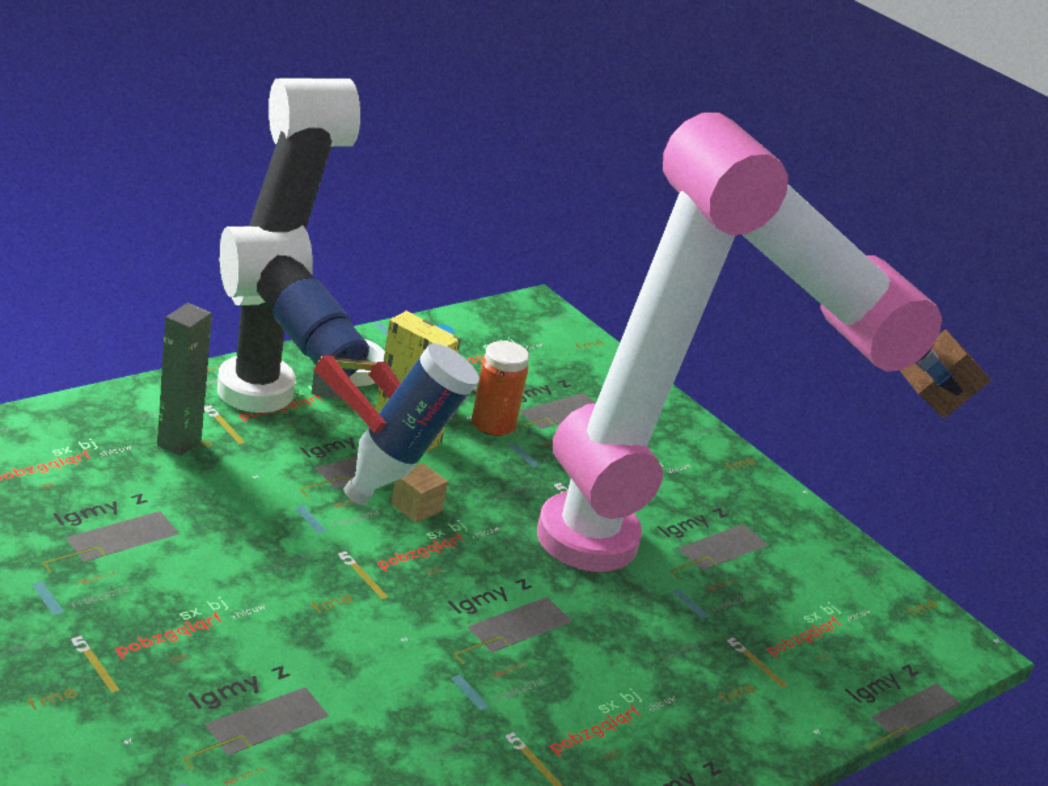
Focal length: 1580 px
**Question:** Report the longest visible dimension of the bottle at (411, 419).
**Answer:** approx. 0.2 m

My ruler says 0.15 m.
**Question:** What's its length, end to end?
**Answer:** 0.15 m

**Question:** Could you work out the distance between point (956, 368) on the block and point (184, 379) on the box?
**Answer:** approx. 0.76 m

